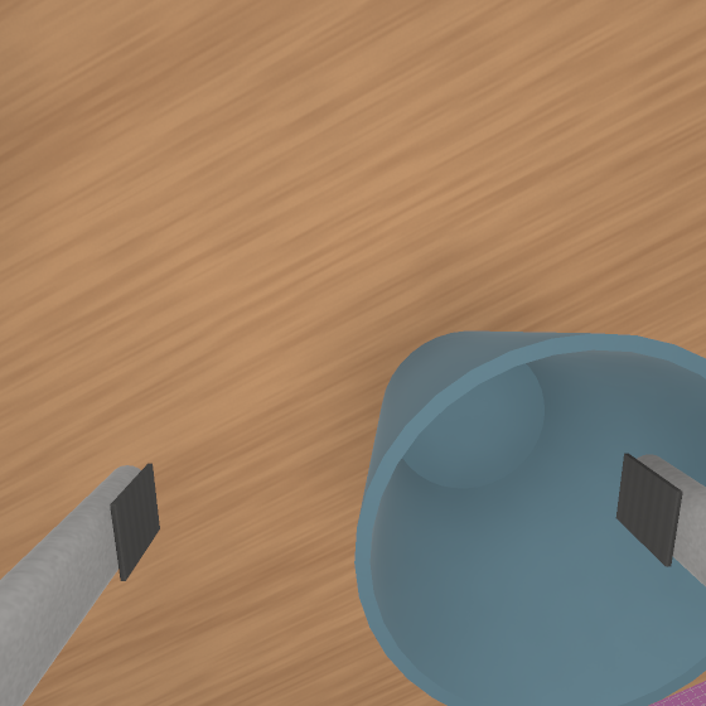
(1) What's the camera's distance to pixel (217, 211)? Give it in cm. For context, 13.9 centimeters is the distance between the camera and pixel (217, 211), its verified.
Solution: 13.9 centimeters
